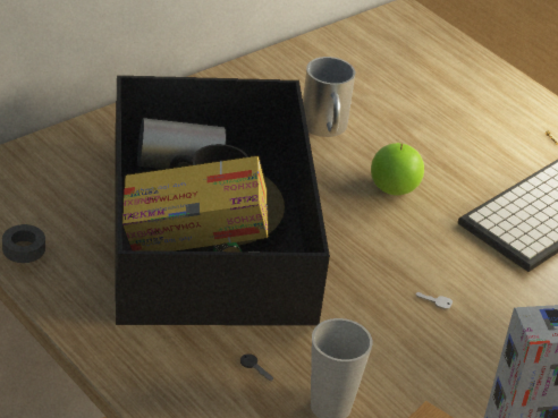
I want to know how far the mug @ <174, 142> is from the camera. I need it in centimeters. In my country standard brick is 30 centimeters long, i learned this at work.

I'd estimate 198 centimeters.

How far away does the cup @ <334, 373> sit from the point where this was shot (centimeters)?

The camera is 166 centimeters from the cup @ <334, 373>.

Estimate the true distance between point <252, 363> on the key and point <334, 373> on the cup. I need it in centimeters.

About 16 centimeters, straight-line.

